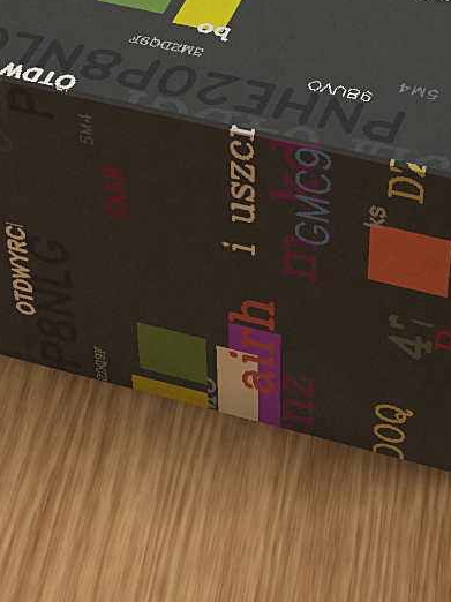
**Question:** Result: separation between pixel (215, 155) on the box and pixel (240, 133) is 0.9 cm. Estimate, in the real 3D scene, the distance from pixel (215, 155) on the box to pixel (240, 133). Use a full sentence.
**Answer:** Going straight from pixel (215, 155) on the box to pixel (240, 133) covers 0.9 cm.

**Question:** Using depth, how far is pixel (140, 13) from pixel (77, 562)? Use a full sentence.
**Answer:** In the real scene, pixel (140, 13) and pixel (77, 562) are separated by 11.7 cm, point to point.

